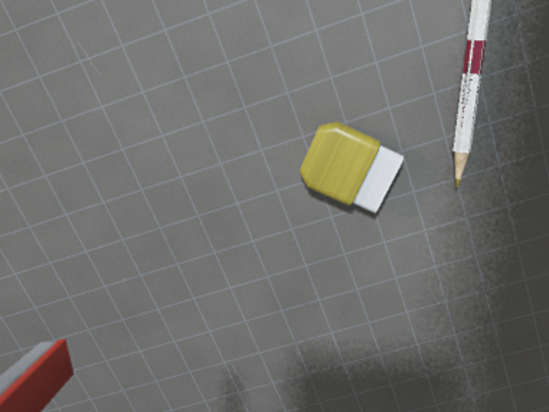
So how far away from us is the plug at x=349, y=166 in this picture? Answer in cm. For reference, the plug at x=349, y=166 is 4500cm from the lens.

4500cm can't be right. It looks like about 19cm.

